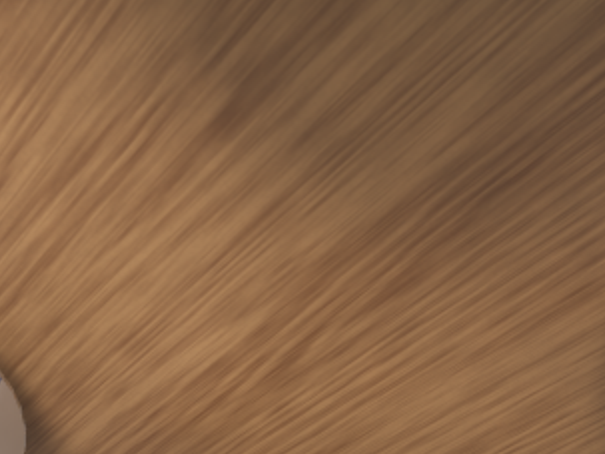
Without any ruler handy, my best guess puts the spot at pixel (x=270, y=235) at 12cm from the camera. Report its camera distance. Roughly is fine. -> Roughly 10cm from the viewpoint.
